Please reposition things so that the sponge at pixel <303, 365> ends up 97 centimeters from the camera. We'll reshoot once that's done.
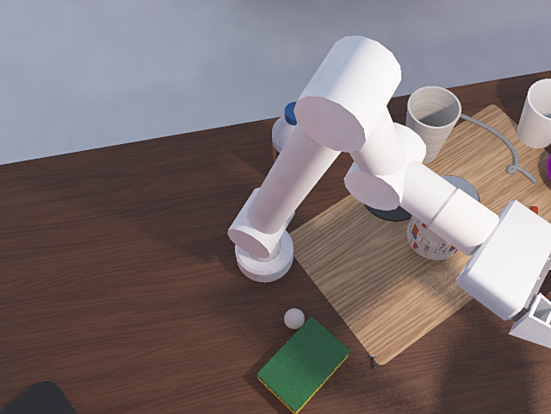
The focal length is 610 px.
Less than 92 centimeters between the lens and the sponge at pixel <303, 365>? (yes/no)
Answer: yes
